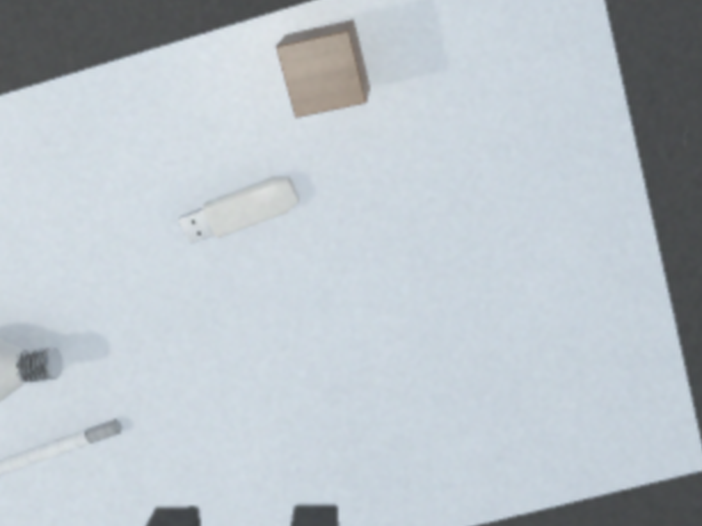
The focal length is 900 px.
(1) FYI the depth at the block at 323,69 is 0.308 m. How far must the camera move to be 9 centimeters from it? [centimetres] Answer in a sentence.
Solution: Going by the figure you gave, it's 21.8 centimeters.
